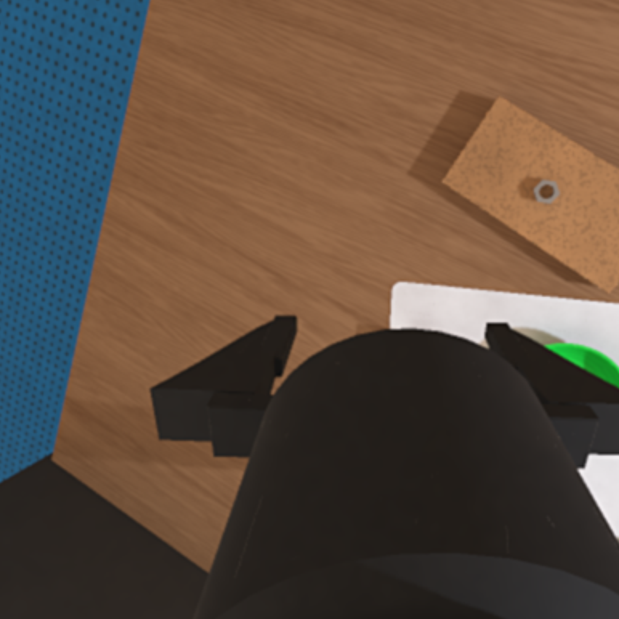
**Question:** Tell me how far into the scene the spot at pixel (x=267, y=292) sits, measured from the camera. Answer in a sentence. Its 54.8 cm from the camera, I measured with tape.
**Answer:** The distance from the camera to the spot at pixel (x=267, y=292) is 54.8 cm.

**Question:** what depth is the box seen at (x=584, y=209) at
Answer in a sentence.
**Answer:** The box seen at (x=584, y=209) has a depth from the camera of 35.2 cm.

